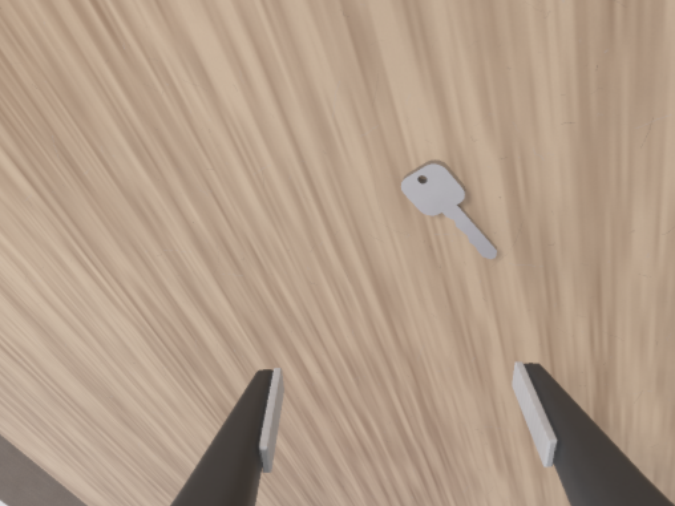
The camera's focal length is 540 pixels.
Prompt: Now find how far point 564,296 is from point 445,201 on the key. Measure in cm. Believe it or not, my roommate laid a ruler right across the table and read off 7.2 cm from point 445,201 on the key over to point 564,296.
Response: 7.2 cm

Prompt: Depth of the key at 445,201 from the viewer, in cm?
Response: 21.7 cm

